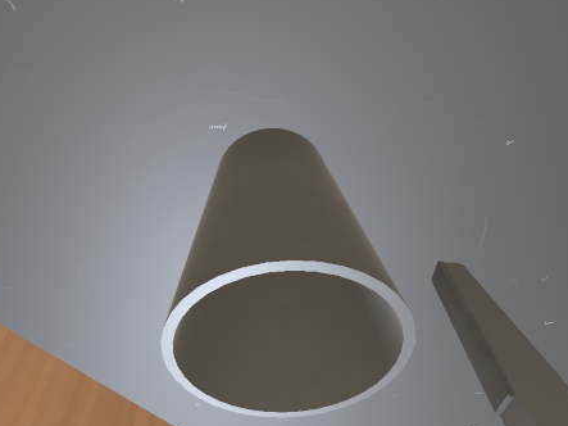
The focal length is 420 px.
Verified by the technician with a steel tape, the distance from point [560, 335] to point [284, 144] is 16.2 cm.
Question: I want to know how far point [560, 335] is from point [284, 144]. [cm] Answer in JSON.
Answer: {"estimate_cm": 16.2}

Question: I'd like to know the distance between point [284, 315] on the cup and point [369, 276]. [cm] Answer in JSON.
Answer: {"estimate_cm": 4.8}

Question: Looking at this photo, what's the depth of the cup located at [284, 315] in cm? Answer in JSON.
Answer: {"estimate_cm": 11.2}

